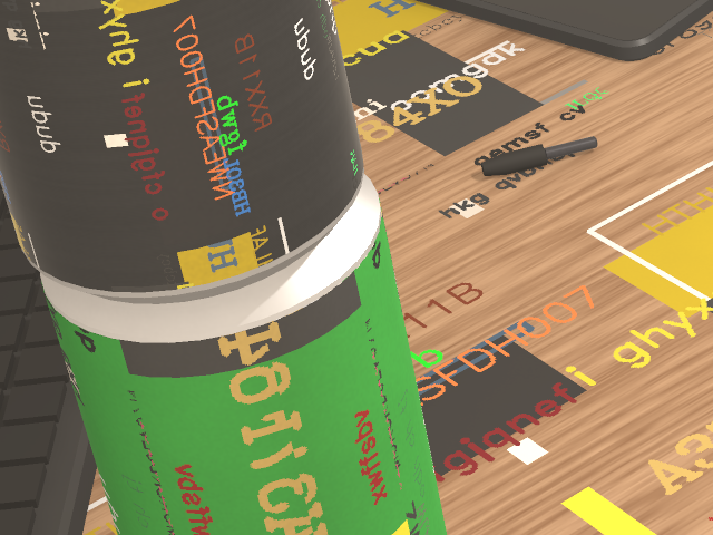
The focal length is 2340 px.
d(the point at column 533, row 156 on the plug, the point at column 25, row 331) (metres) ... 0.18
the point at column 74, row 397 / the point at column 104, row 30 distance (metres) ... 0.39
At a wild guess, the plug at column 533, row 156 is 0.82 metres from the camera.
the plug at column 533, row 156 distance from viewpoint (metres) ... 0.77
